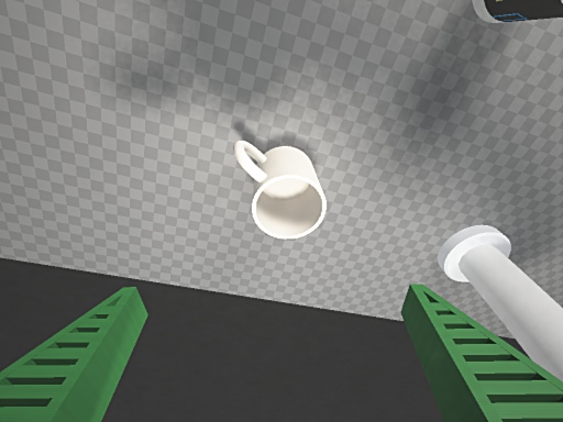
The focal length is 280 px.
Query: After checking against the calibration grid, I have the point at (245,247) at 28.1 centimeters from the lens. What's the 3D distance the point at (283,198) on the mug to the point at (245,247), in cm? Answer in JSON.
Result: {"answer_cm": 6.9}
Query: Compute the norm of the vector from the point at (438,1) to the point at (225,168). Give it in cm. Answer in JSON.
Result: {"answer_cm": 19}
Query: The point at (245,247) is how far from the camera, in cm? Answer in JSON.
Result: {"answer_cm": 28.1}
